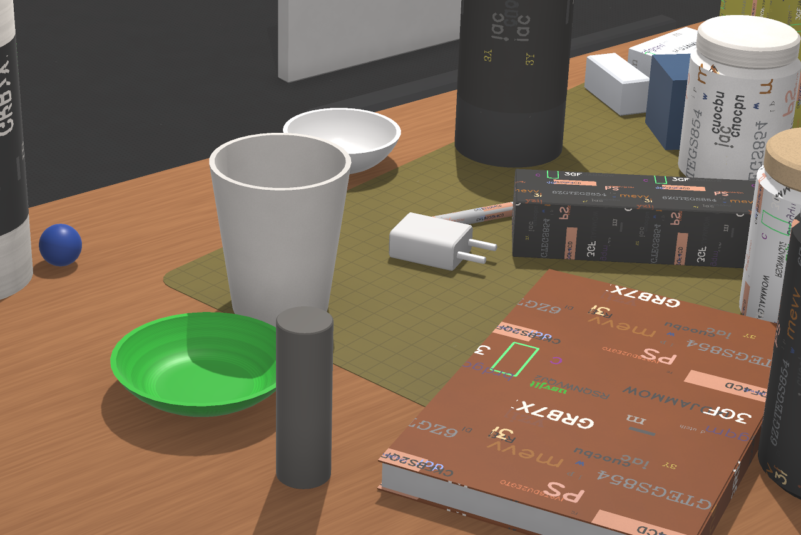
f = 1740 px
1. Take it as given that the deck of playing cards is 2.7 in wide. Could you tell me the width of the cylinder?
1 in
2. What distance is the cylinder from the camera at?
32.3 in
